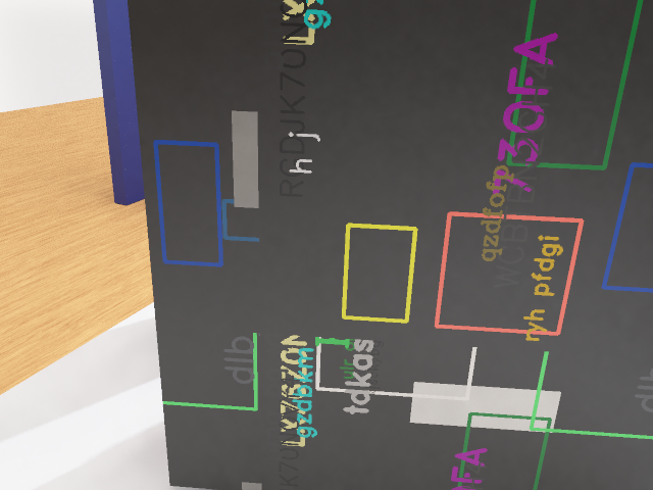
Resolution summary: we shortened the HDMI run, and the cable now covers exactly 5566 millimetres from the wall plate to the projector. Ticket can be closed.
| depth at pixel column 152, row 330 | 357 millimetres |
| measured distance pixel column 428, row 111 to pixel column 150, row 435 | 194 millimetres |
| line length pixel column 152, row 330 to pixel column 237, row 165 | 200 millimetres |
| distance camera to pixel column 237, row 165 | 189 millimetres |
